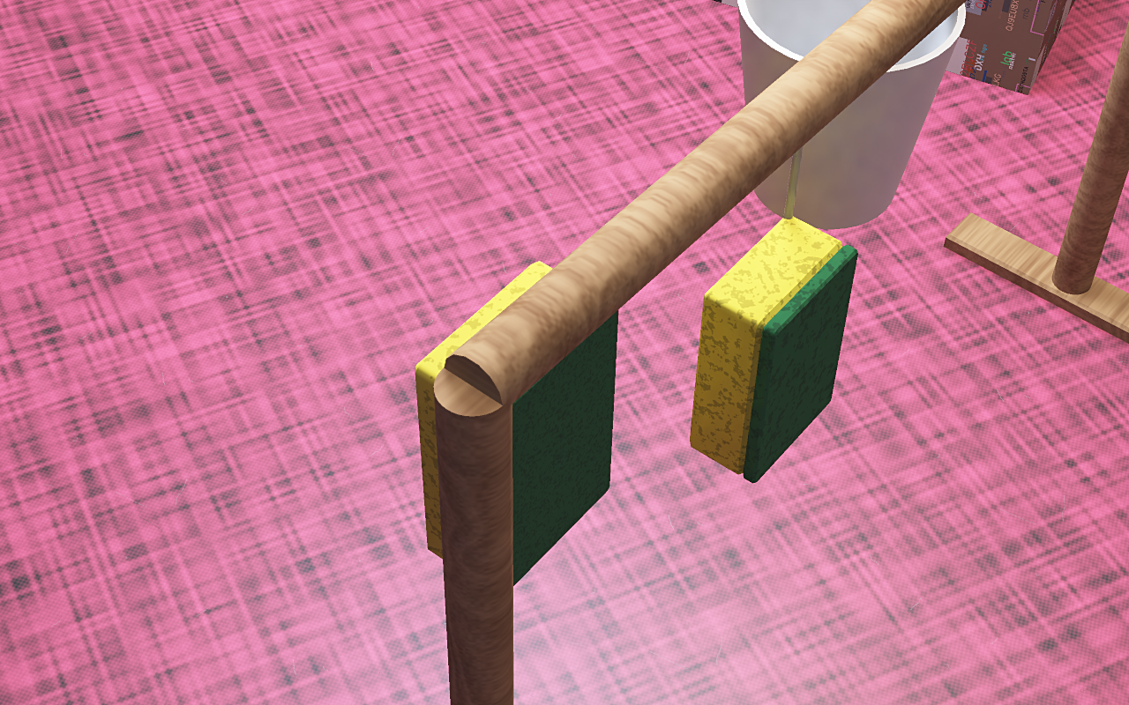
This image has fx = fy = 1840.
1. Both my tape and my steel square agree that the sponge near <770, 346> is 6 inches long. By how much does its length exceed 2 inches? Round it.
It works out to 4 inches.
